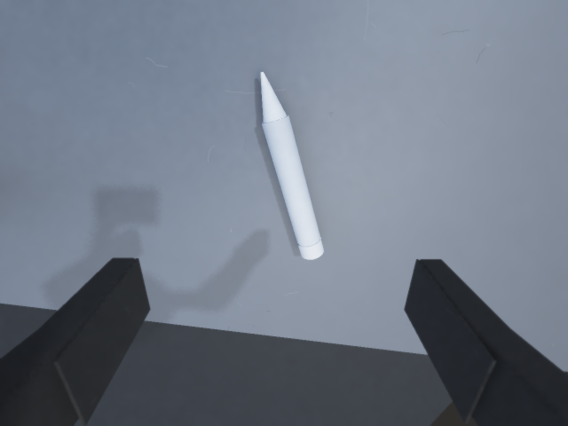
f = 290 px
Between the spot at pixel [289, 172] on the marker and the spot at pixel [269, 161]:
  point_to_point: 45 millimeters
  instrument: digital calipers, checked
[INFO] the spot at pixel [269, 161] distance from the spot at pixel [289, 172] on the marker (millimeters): 45
